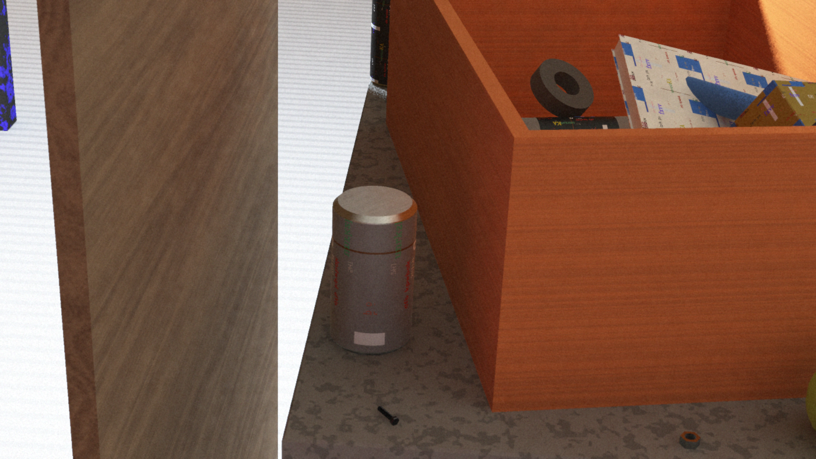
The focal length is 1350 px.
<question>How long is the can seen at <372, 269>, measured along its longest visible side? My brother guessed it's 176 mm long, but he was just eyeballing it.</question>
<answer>Approximately 133 mm.</answer>
